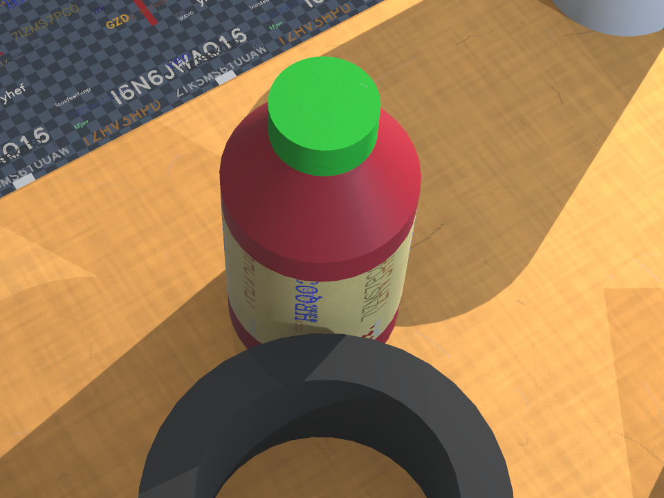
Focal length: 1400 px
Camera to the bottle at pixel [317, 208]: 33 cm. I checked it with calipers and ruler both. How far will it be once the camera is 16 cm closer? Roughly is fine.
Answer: 17 cm
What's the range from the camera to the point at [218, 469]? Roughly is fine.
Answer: 37 cm
